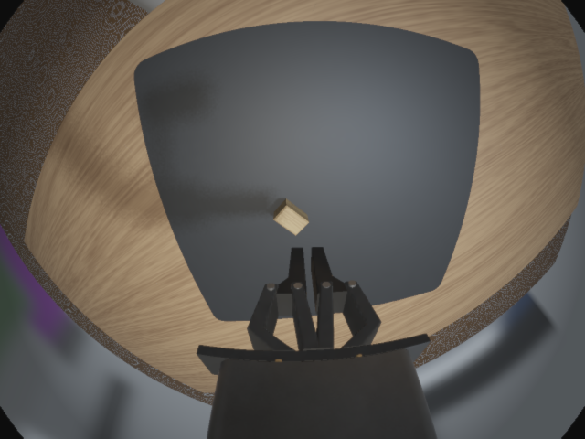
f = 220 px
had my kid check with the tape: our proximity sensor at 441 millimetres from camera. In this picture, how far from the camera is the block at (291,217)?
226 millimetres
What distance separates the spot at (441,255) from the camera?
298 millimetres
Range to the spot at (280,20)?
147 millimetres
